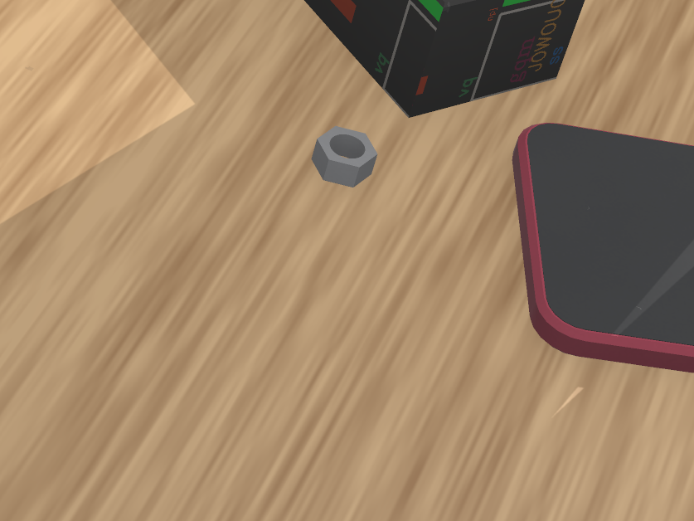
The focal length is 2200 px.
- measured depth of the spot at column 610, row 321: 19.5 in.
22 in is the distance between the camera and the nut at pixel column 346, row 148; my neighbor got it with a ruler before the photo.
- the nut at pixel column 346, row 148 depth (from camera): 22 in.
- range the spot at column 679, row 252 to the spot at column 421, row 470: 4 in.
